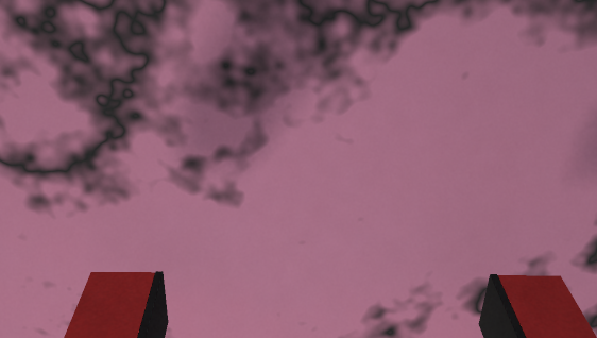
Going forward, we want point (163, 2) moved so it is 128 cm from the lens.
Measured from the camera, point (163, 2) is 11 cm away.
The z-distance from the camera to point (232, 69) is 12 cm.
